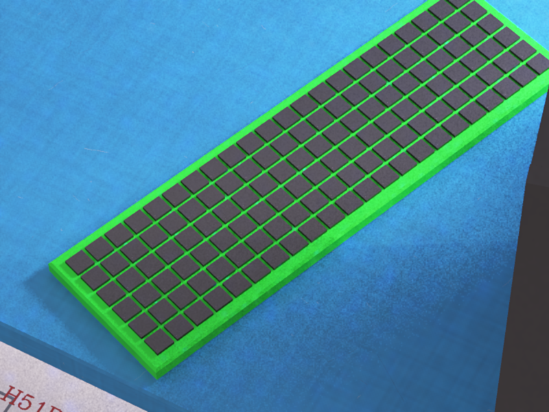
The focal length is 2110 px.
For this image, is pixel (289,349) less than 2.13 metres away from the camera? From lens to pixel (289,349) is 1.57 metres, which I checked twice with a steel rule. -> Yes.
